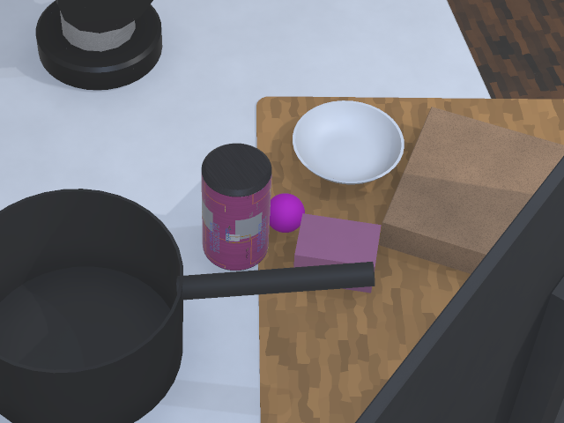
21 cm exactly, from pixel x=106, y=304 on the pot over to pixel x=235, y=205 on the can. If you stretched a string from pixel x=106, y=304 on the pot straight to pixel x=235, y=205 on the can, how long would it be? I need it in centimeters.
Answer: 21
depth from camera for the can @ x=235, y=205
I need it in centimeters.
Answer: 154
